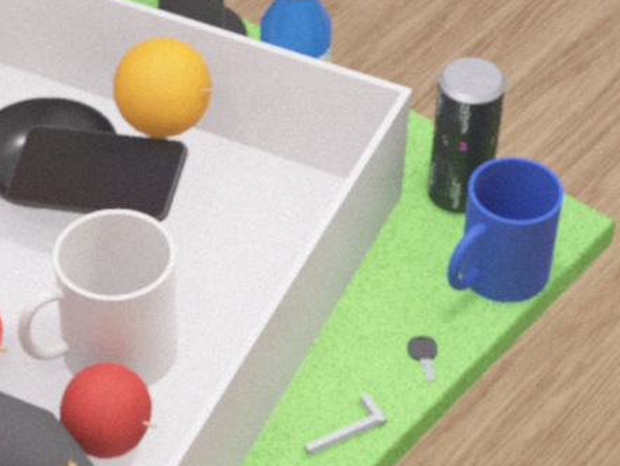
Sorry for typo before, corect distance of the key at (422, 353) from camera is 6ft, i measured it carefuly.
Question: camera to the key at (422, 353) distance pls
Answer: 6ft

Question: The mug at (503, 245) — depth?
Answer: 6ft

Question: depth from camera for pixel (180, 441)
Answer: 6ft

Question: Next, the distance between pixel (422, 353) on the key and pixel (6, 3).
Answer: 2ft

